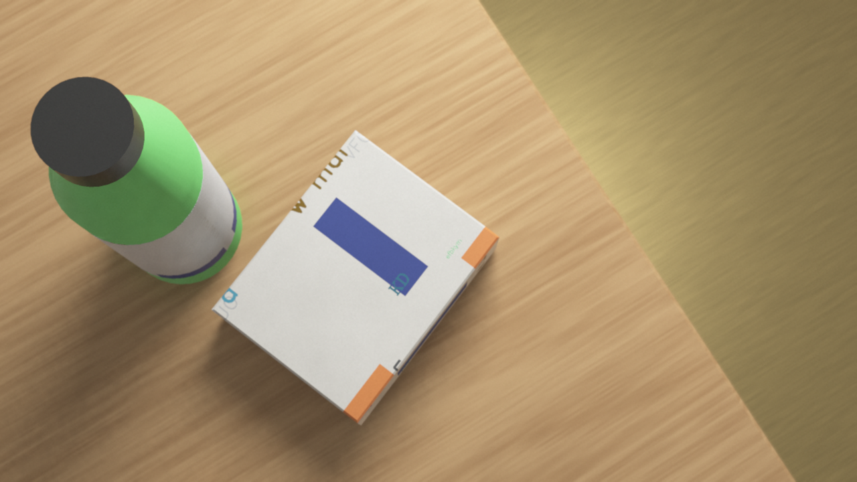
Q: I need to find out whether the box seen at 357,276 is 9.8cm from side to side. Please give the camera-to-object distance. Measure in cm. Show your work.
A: True size ≈ 7.2 cm
Endpoints: (283, 219), (431, 332)
Size in pixels = √((431 - 283)² + (332 - 219)²) = 186 px
Focal length ≈ 1180 px
Depth = focal length · true size / size in pixels = 1180 · 7.2 / 186 = 45.7 cm
